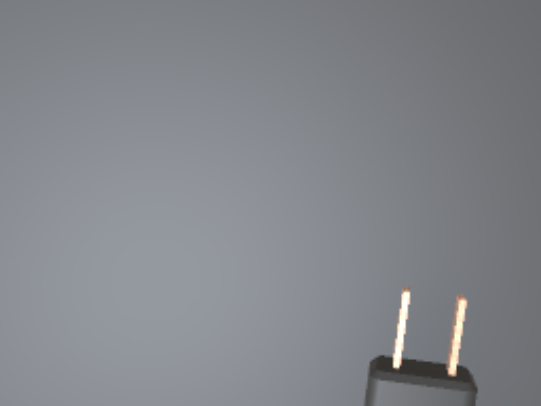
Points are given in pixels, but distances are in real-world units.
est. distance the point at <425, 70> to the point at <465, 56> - 10 millimetres
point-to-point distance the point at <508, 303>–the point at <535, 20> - 66 millimetres
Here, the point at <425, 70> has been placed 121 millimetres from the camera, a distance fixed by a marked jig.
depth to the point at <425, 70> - 121 millimetres
